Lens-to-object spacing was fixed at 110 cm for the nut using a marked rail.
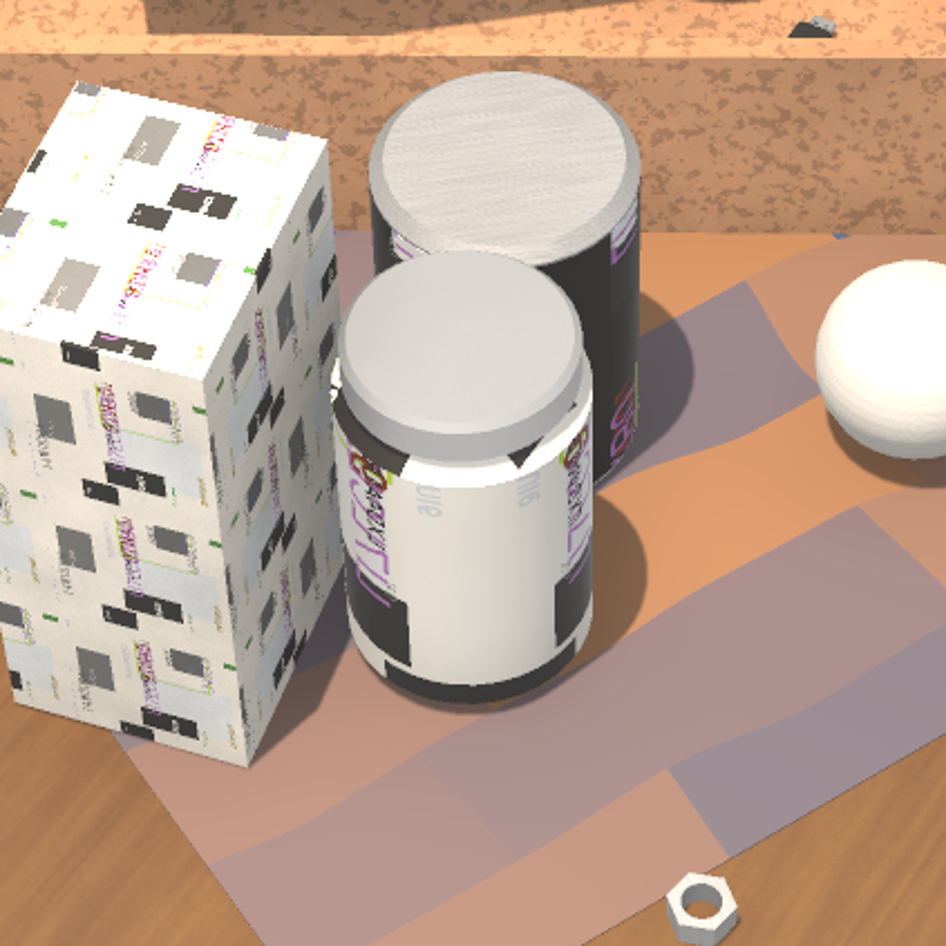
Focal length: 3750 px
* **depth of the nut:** 110 cm
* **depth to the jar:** 106.9 cm
